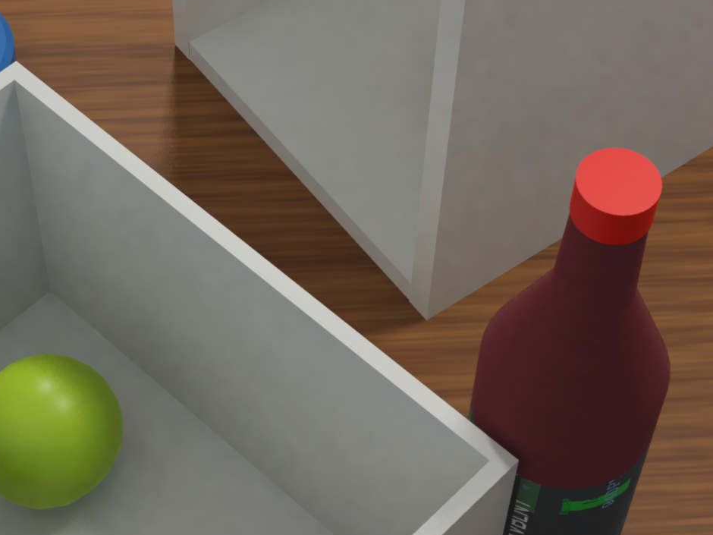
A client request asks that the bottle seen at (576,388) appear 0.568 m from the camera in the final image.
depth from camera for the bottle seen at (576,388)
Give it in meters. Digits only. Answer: 0.703
